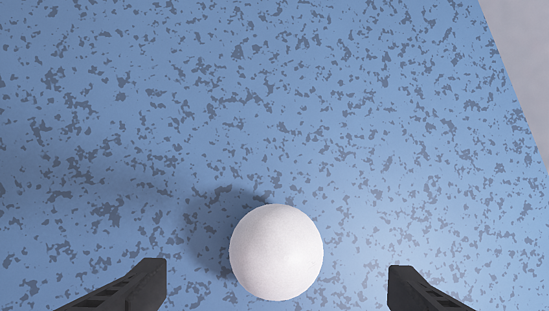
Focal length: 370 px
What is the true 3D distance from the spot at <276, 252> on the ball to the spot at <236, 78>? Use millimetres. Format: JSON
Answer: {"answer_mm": 127}
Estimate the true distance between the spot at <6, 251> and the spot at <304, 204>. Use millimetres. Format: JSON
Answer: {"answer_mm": 187}
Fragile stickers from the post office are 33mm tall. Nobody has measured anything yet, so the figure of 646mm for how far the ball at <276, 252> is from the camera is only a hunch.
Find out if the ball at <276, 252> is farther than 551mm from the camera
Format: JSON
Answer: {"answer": false}
